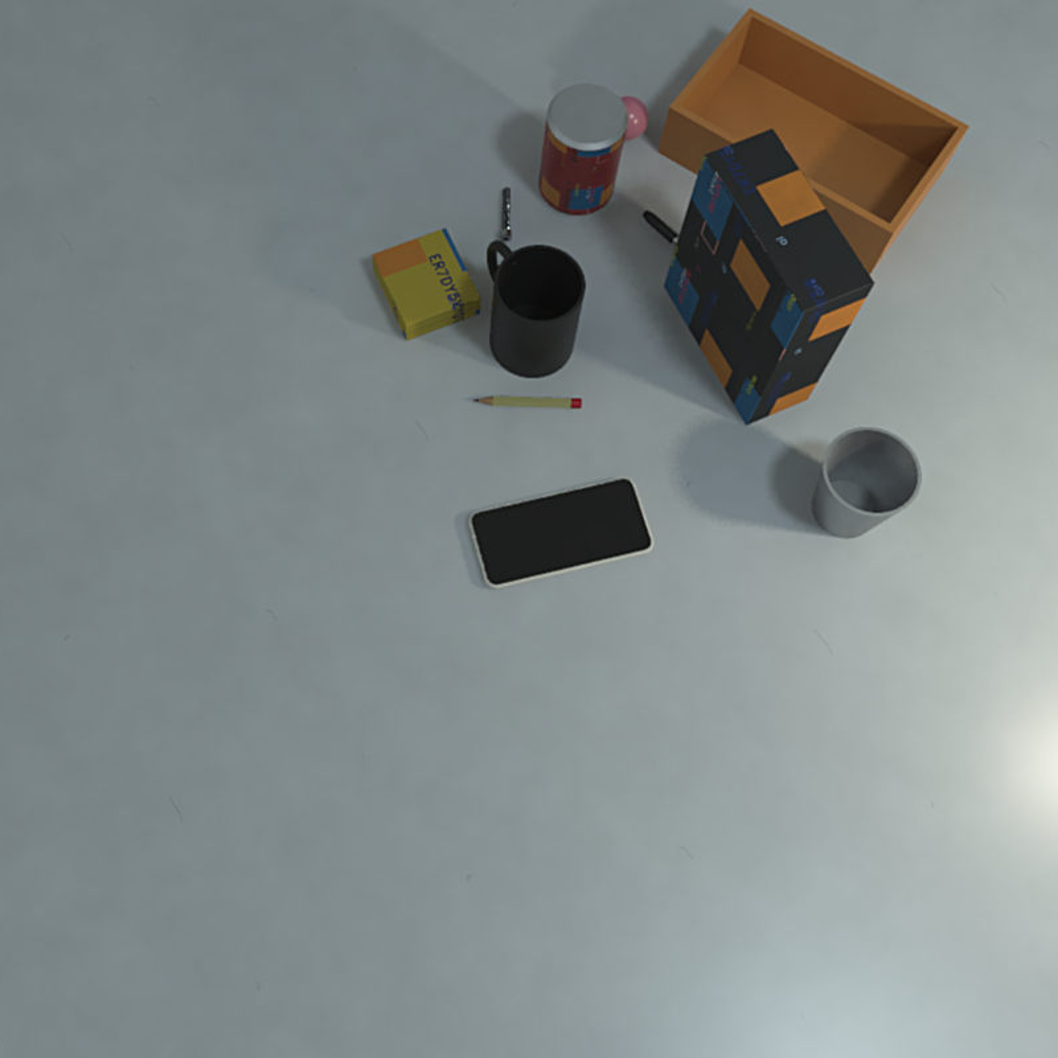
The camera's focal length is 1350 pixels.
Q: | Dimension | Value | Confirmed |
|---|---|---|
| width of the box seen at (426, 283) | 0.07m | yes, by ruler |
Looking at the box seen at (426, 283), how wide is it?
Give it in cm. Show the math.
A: Actual size = 7.0 cm (given)
No estimate is needed, so the answer is 7.0 cm.
